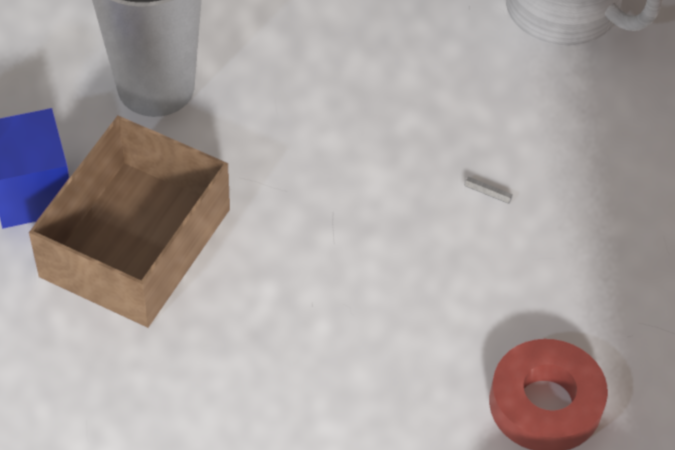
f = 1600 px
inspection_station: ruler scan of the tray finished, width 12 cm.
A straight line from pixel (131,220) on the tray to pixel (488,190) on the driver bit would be 30.3 cm long.
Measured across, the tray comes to 12 cm.
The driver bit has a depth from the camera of 135.5 cm.
